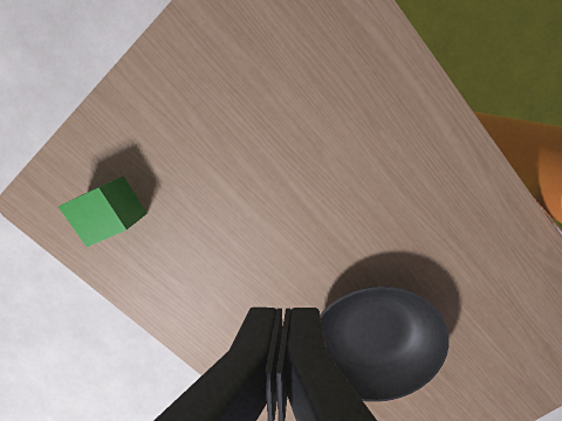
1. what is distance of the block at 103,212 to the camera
Maybe 308 millimeters.
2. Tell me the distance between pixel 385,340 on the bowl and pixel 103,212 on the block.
Looks like 300 millimeters.
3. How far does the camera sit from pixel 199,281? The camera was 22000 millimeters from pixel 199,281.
About 370 millimeters, going by the photo. Is 22000 millimeters a typo?
